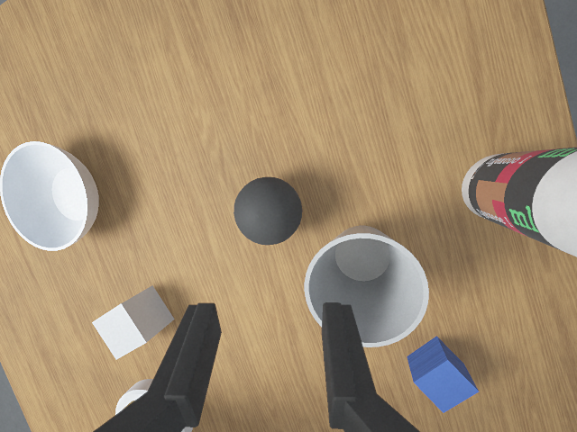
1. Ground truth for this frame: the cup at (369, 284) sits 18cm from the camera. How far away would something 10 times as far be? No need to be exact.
That comes to 180cm.
